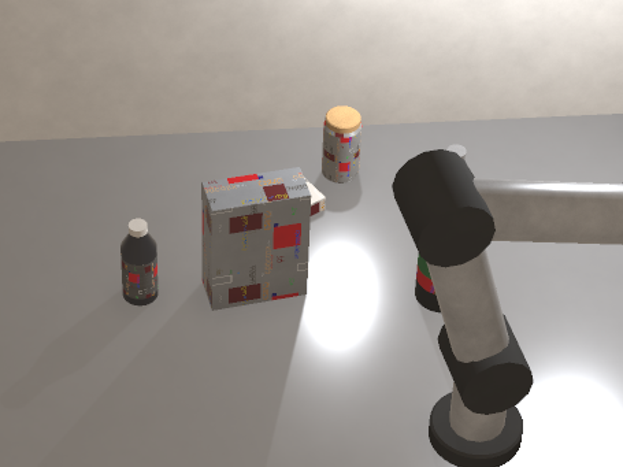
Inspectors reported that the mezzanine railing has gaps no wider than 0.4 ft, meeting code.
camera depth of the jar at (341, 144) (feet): 11.3
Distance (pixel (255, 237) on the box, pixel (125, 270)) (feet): 0.7
